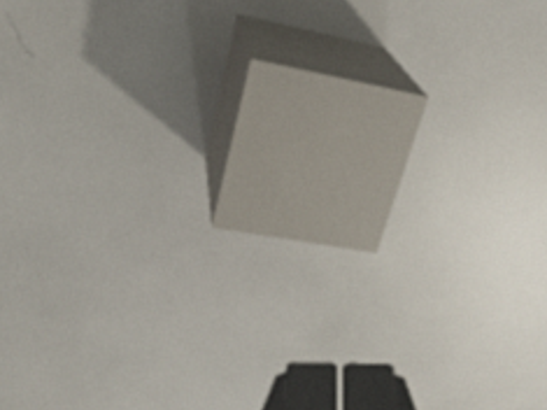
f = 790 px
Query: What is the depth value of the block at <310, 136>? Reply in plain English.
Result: 16 centimetres or so.
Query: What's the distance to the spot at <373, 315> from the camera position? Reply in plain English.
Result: About 22 centimetres from the camera.
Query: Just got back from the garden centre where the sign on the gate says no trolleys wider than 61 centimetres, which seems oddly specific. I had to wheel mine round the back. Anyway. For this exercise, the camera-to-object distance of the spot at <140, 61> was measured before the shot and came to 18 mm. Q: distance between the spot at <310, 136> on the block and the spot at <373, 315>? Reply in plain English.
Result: I'd say 8 centimetres.
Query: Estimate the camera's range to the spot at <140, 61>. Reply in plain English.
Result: I think there's been a mix-up: it looks like 18 centimetres, not 18 mm.
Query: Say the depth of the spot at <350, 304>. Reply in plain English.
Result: I'd say 22 centimetres.
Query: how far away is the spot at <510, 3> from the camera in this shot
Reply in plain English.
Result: The spot at <510, 3> sits about 19 centimetres away.
